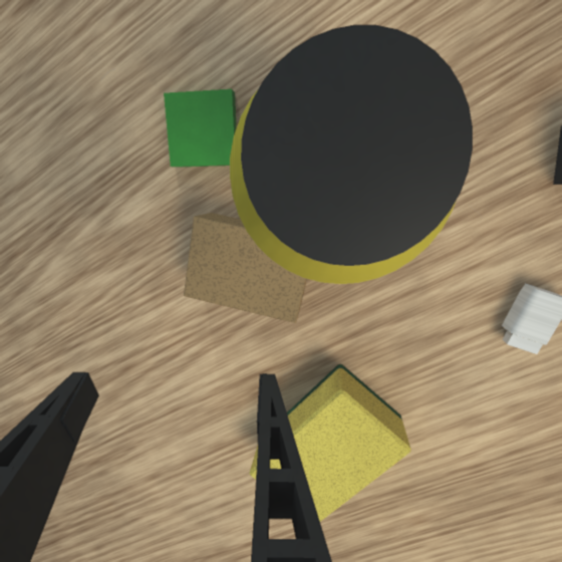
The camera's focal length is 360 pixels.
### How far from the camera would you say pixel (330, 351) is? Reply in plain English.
273 mm or so.

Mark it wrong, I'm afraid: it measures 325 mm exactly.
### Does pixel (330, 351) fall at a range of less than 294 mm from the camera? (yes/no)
no

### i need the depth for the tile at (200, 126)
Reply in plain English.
282 mm from the camera.

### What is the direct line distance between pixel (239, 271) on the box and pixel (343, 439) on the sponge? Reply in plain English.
Straight line: 162 mm.

